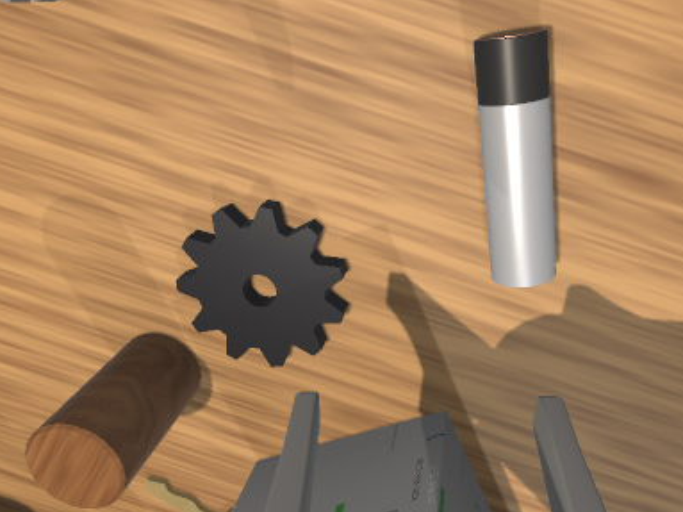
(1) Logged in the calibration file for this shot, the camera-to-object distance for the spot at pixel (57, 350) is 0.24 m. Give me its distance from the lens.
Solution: 0.24 m, as you mentioned.
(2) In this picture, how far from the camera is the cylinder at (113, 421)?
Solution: It's 0.184 m away.
